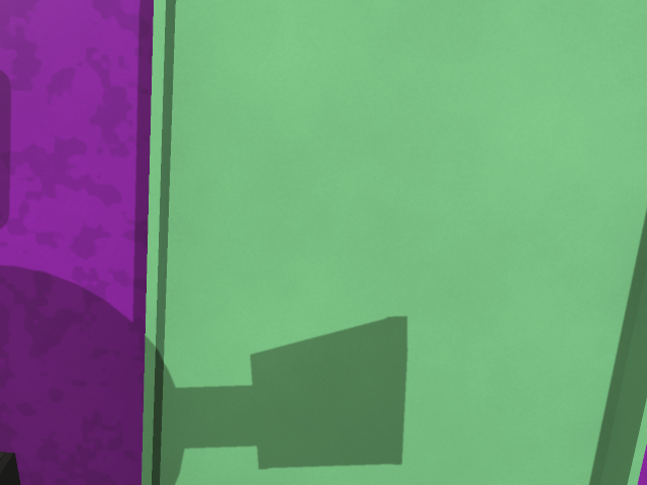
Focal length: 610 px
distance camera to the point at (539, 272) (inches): 7.4
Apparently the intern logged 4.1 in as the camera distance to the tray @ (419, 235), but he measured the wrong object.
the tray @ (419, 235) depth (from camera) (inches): 7.2
